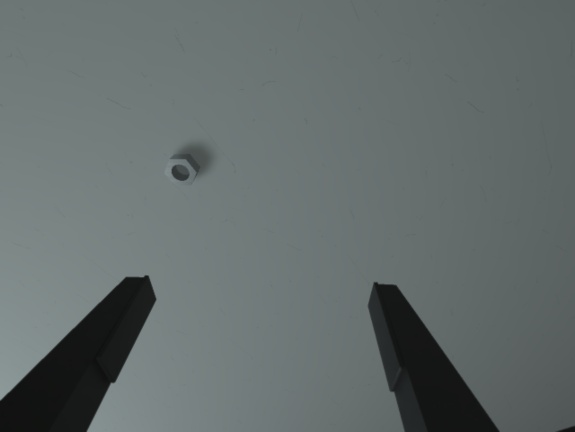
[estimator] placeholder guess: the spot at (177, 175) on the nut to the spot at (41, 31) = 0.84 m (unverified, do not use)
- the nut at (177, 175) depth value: 0.28 m
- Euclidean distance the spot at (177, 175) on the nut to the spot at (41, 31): 0.14 m
